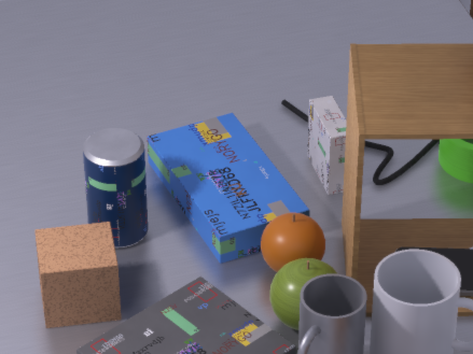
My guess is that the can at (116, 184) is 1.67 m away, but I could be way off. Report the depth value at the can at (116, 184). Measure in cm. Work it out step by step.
Physical size ≈ 6.4 cm
Edge pixels: (87, 189), (146, 186)
Apparent size = √((146 - 87)² + (189 - 186)²) = 59 px
Focal length ≈ 1830 px
Depth = focal length × physical size / apparent size = 1830 × 6.4 / 59 = 198.5 cm
